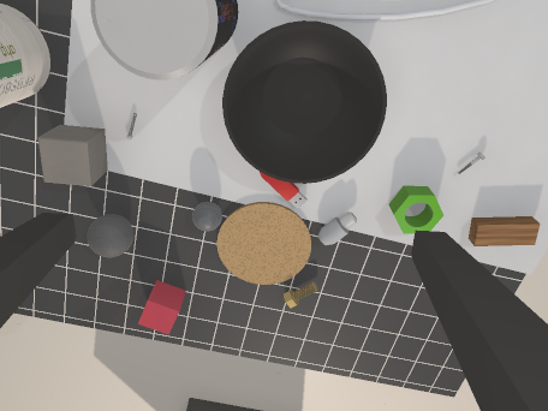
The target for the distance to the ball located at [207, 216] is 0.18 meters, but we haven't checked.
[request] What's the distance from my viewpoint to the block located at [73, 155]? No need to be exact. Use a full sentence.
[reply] The camera sees the block located at [73, 155] at a depth of 0.34 meters.
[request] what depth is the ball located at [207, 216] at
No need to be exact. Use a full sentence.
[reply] The ball located at [207, 216] is at a depth of 0.37 meters.
